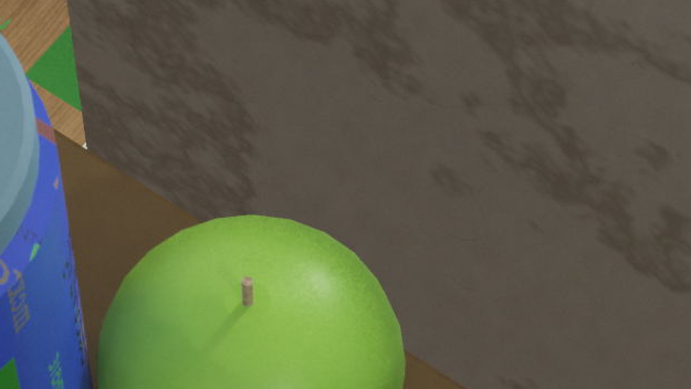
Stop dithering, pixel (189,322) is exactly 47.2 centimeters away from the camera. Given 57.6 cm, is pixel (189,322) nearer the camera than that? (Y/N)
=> Y
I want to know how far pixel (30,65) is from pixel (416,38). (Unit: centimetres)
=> 43.8 cm
